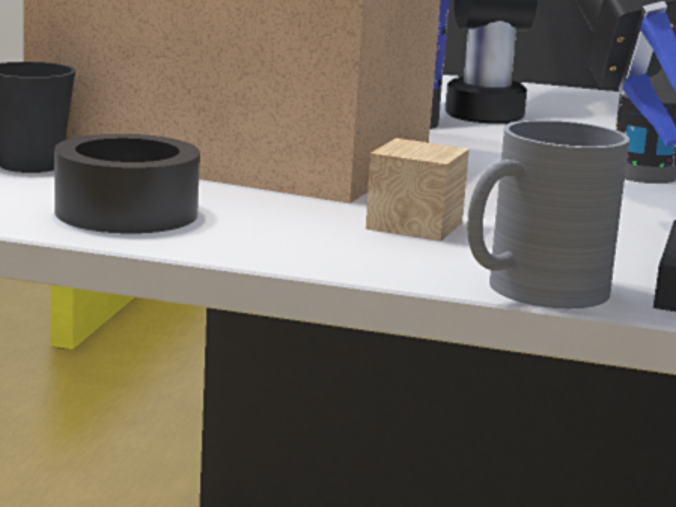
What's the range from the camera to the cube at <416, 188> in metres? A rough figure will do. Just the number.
0.99
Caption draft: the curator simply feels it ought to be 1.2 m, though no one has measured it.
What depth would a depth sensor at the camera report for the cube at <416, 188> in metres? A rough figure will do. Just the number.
0.99
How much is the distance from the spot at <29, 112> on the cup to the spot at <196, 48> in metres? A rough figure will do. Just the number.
0.14
